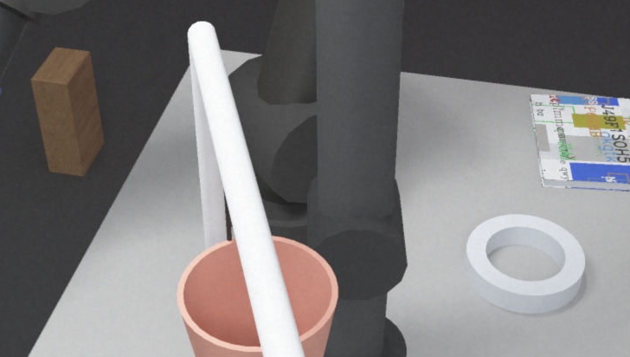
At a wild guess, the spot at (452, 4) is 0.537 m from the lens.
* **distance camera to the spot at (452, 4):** 3.209 m
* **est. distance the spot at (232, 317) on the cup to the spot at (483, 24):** 2.683 m
